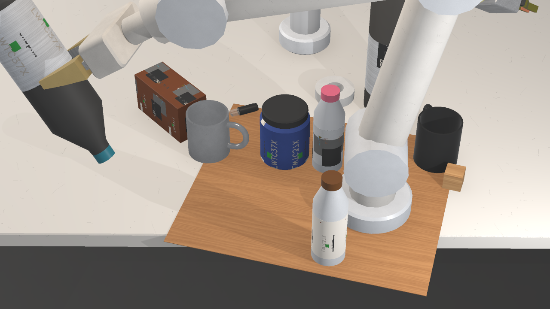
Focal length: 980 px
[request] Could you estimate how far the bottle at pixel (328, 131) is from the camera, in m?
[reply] Close to 1.56 m.
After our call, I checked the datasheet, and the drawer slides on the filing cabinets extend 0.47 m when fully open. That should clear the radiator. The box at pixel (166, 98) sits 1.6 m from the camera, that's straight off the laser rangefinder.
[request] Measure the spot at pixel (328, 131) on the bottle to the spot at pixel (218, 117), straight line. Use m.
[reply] It comes to 0.2 m.
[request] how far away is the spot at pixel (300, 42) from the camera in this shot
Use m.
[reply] The camera is 1.8 m from the spot at pixel (300, 42).
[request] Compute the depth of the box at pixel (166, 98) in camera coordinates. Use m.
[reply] The depth is 1.6 m.
